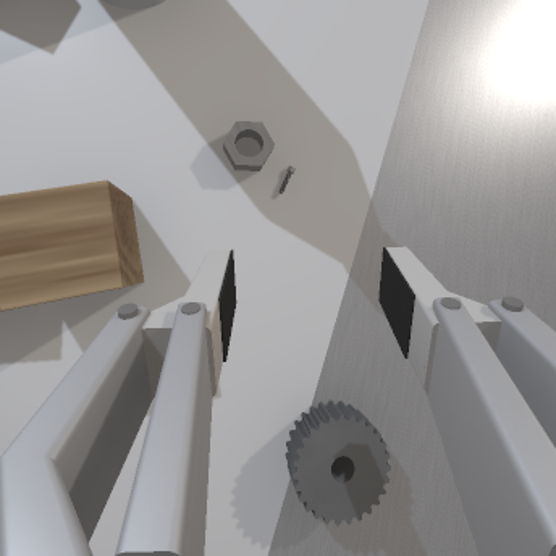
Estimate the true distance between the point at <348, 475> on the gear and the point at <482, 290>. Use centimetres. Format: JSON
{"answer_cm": 13.5}
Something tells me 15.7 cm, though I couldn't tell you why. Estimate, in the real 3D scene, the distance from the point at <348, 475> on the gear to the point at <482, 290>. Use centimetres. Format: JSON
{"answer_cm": 13.5}
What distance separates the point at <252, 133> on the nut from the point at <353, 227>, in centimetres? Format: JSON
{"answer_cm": 8.3}
